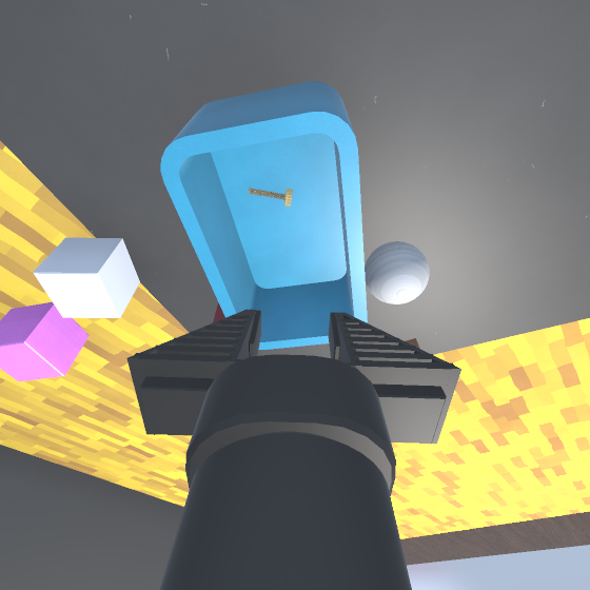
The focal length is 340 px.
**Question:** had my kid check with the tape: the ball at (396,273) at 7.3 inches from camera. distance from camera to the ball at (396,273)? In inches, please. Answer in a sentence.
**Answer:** No need to estimate: it's 7.3 inches.

